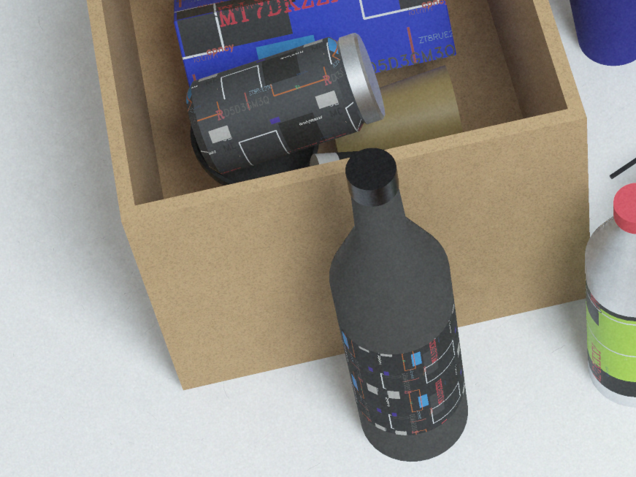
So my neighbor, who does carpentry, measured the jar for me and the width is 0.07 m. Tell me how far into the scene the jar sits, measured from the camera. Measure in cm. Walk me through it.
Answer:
True size ≈ 7.0 cm, as given
Endpoints: (268, 56), (299, 150)
Size in pixels = sqrt((299 - 268)^2 + (150 - 56)^2) = 99 px
Focal length ≈ 2060 px
Depth = focal length * true size / size in pixels = 2060 * 7.0 / 99 = 145.7 cm
